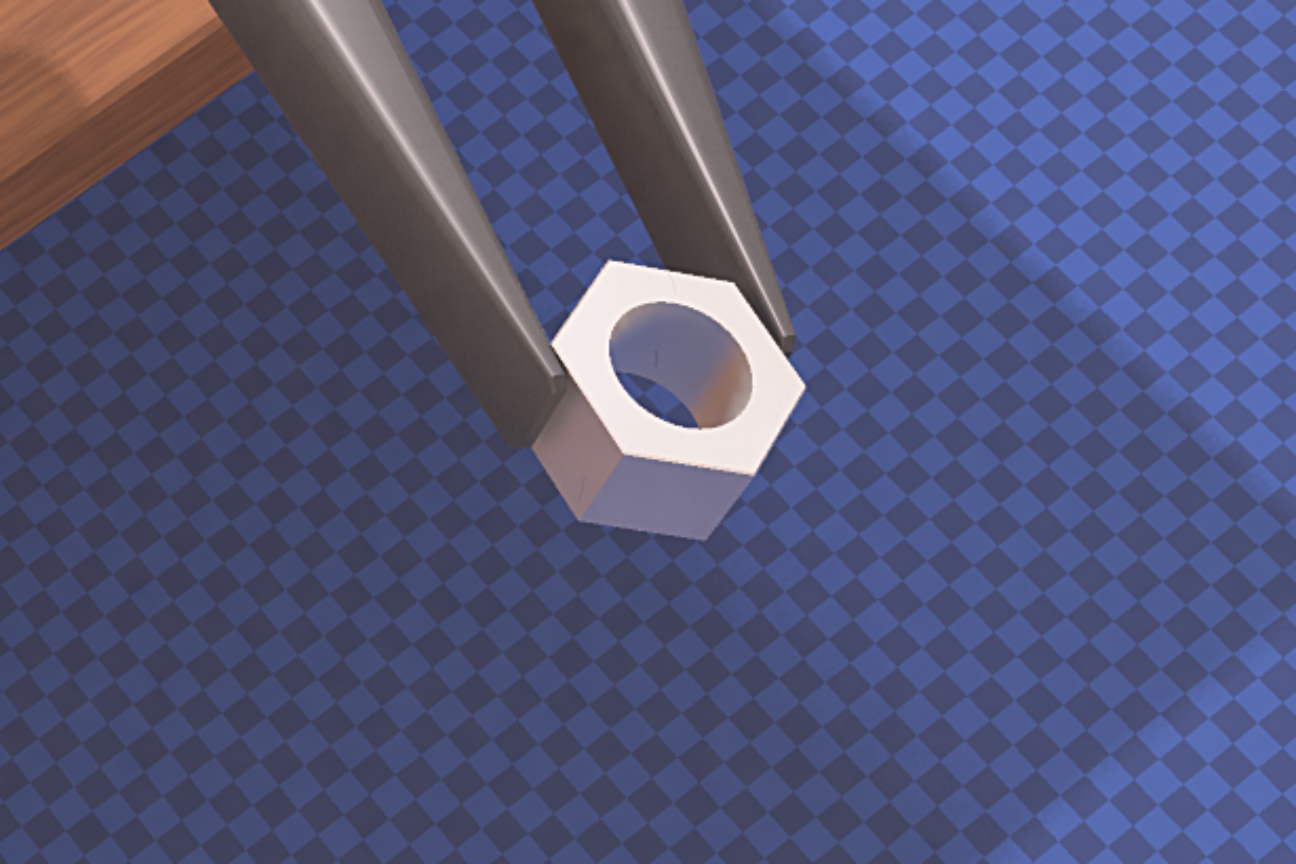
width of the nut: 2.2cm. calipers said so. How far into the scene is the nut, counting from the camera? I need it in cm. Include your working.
Physical span = 2.2 cm (given)
Endpoints: (564, 384), (782, 425)
Span in the image = sqrt((782 - 564)^2 + (425 - 384)^2) = 222 px
Focal length ≈ 2640 px
Depth = focal length * physical span / span in the image = 2640 * 2.2 / 222 = 26.2 cm
